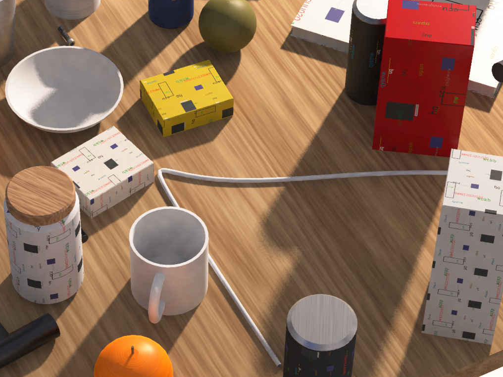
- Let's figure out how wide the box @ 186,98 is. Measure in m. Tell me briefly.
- That'd be about 0.09 m.
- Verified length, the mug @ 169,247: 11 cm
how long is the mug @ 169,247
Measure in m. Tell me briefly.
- It's 0.11 m long.
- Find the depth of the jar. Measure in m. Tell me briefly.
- The depth is 1.79 m.
